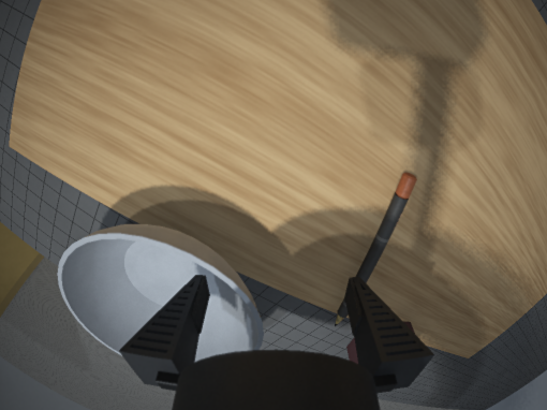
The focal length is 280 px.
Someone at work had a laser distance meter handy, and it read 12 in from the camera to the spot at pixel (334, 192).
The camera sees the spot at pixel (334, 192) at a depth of 12 in.
